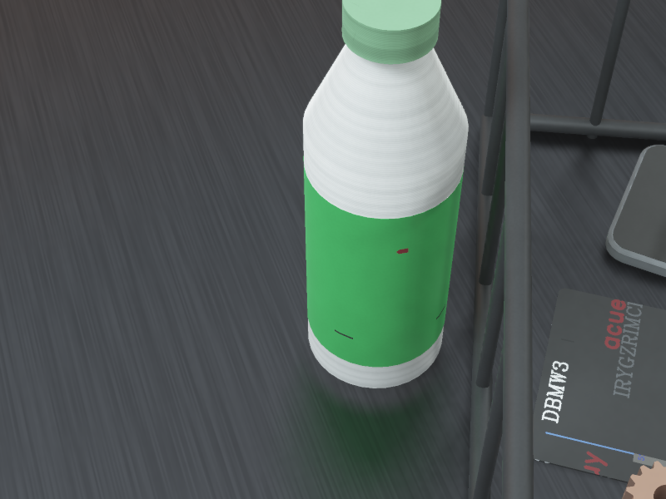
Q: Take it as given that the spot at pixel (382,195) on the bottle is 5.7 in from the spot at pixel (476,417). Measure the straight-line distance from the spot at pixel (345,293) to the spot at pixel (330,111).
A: 4 in
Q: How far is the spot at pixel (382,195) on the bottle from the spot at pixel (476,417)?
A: 5.7 in
